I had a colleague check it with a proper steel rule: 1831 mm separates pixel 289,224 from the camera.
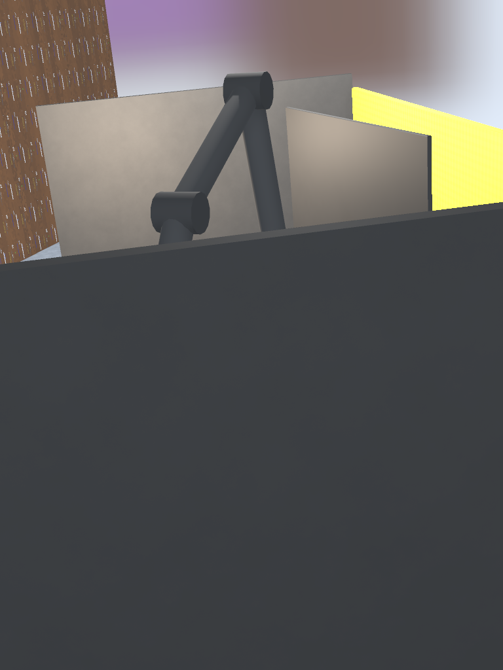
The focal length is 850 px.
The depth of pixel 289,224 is 1831 mm.
